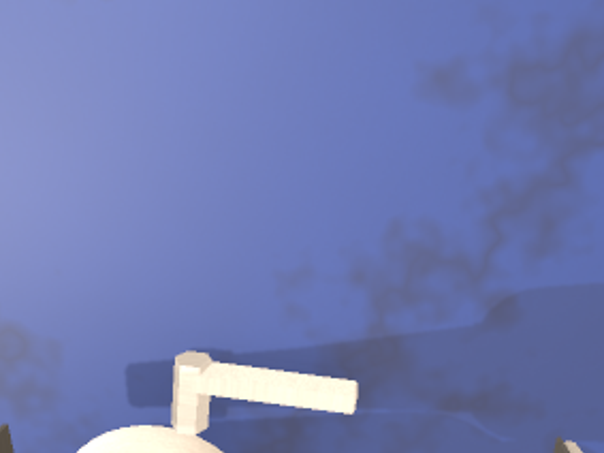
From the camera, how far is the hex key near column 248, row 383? approximately 11.3 centimeters
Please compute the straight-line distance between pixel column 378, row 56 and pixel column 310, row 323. approximately 5.2 centimeters
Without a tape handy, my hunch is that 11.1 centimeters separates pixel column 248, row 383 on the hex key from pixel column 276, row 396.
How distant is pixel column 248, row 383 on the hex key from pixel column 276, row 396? approximately 0.6 centimeters
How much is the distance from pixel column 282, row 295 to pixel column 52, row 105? approximately 5.4 centimeters
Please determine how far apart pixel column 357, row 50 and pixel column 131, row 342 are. approximately 7.2 centimeters
